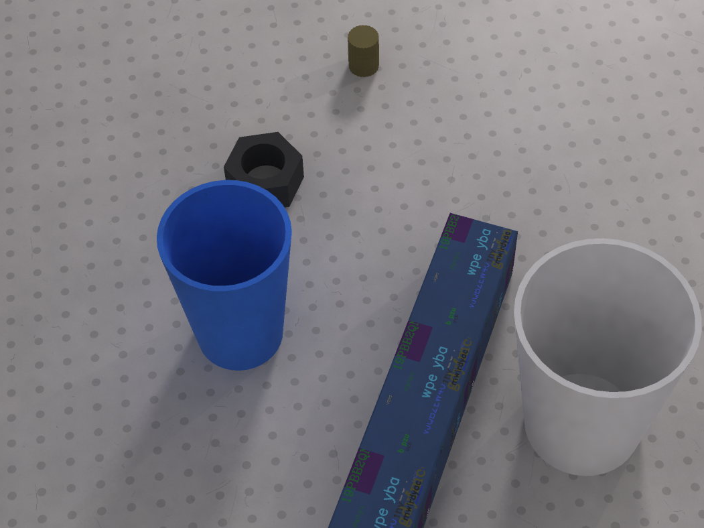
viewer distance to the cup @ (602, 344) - 75 cm
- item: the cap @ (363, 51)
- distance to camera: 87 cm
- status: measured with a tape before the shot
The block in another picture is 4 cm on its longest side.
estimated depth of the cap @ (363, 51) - 87 cm
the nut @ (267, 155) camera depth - 85 cm
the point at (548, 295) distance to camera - 71 cm
